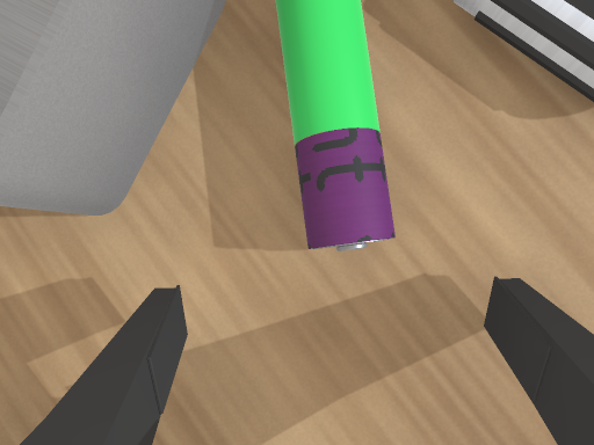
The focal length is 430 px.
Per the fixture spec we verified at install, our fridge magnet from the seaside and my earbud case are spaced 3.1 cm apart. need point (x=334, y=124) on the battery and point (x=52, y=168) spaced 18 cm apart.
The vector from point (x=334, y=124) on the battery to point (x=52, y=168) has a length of 6.3 cm.
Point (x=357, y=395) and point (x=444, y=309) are 3.2 cm apart.
